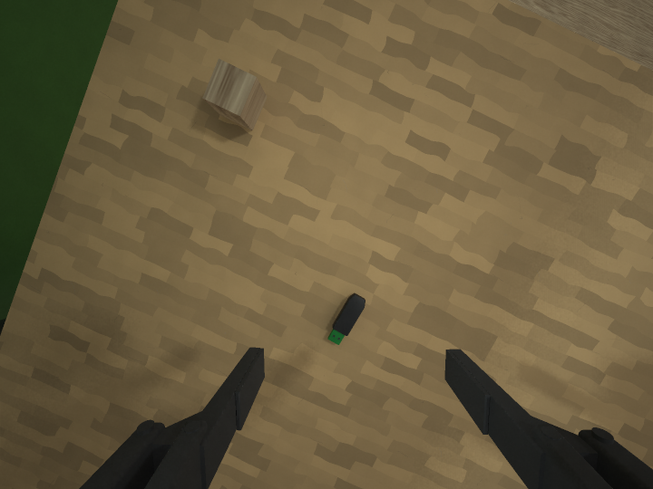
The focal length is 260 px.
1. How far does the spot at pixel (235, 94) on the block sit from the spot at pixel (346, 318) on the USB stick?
8.1 inches
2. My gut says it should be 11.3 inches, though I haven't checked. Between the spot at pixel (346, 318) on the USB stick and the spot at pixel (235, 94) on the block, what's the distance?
8.1 inches
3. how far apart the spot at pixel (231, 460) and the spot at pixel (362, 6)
17.4 inches
